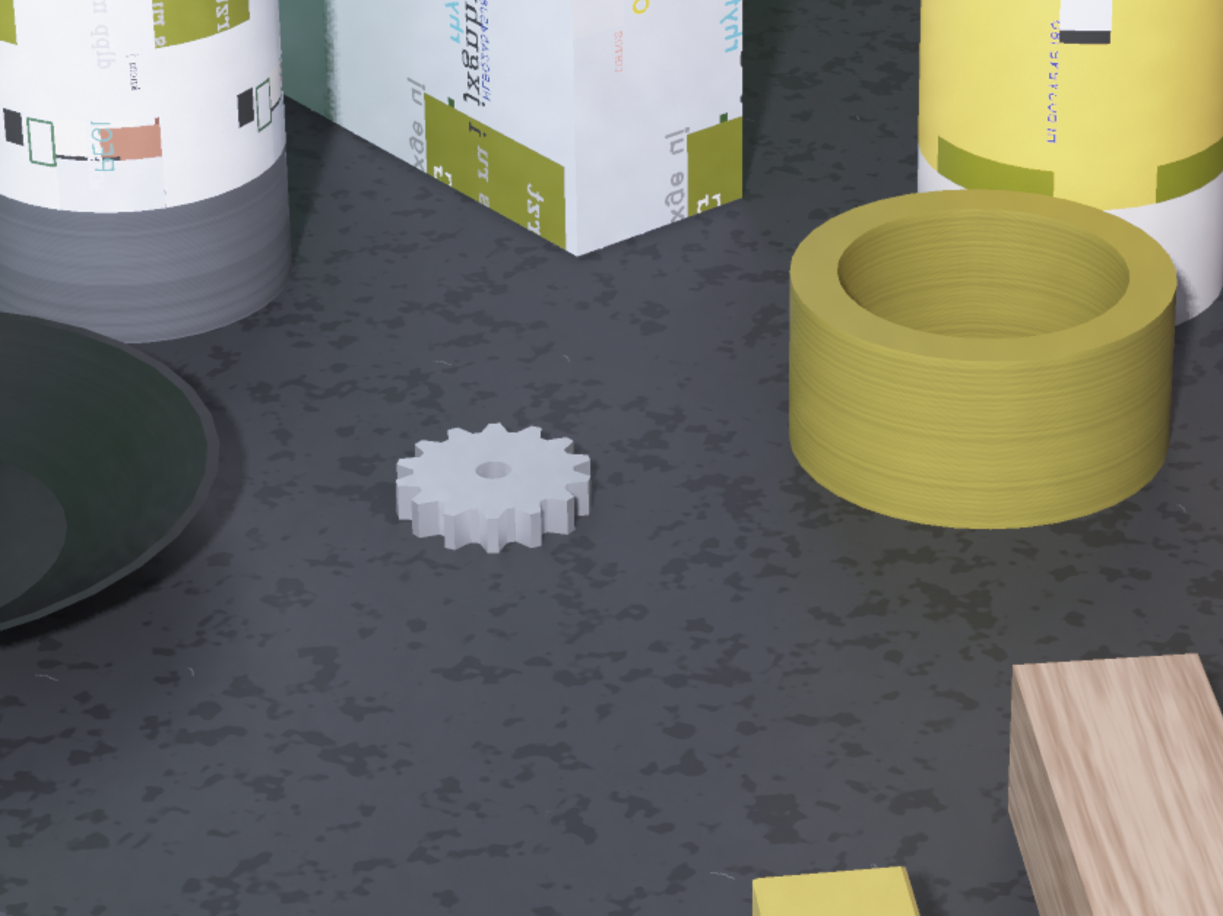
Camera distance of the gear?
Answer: Roughly 105.4 cm.
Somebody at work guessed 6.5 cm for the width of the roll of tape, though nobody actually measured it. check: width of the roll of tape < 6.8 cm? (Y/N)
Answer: N.
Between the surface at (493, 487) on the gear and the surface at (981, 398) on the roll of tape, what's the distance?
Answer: Roughly 12.6 cm.
